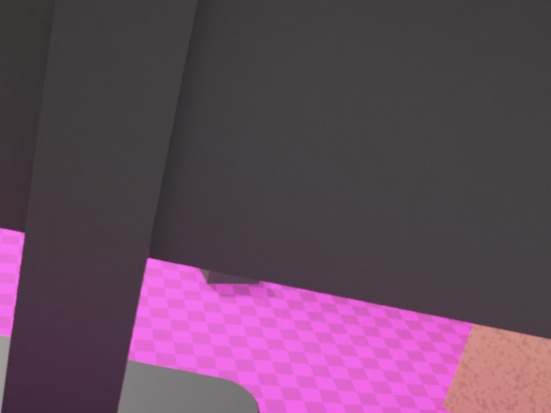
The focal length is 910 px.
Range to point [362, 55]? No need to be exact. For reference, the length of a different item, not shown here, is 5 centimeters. Around 39 centimeters
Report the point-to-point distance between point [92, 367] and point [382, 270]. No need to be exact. Around 15 centimeters
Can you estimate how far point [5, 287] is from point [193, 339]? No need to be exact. Around 13 centimeters
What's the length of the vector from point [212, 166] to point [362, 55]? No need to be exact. Around 8 centimeters
